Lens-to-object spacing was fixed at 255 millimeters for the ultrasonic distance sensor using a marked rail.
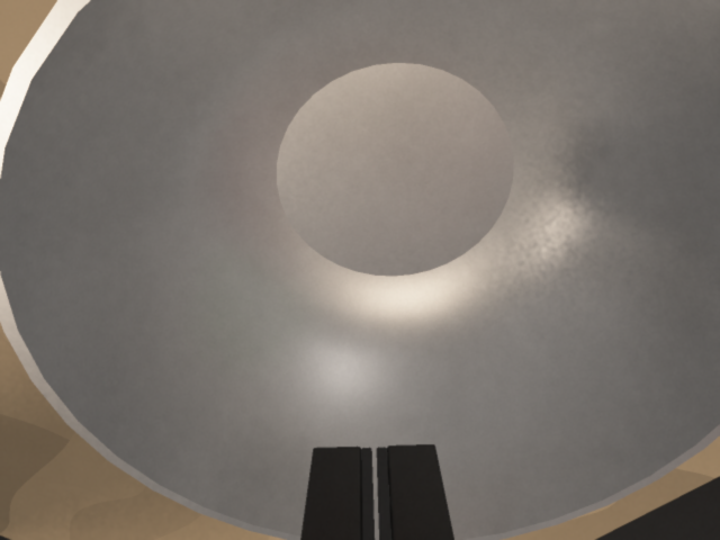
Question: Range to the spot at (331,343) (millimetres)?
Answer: roughly 207 millimeters

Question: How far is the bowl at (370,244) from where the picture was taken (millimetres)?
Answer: roughly 198 millimeters

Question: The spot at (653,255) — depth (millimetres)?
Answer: roughly 172 millimeters

